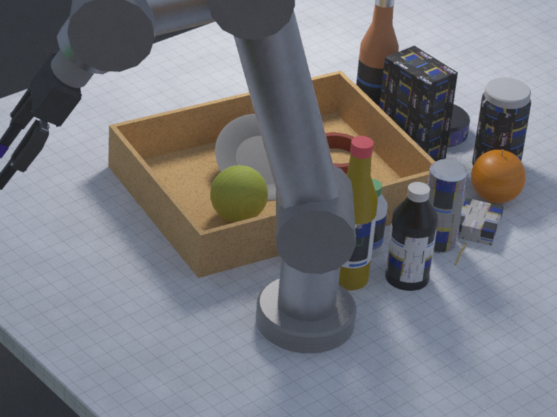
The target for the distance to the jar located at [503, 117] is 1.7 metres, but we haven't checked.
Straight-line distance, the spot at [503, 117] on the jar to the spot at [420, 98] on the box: 0.13 metres.
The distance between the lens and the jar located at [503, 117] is 2.96 metres.
